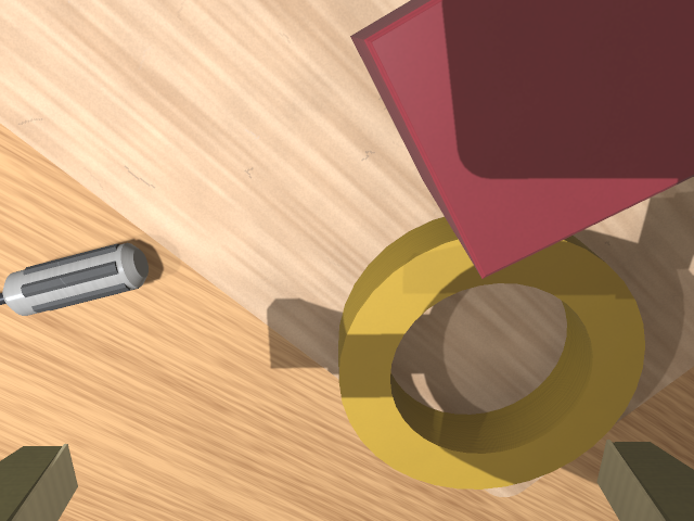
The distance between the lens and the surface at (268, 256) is 20.6 centimeters.
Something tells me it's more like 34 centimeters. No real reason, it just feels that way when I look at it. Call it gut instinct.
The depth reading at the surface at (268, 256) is 20.6 centimeters.
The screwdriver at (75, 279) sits 18.8 centimeters from the camera.
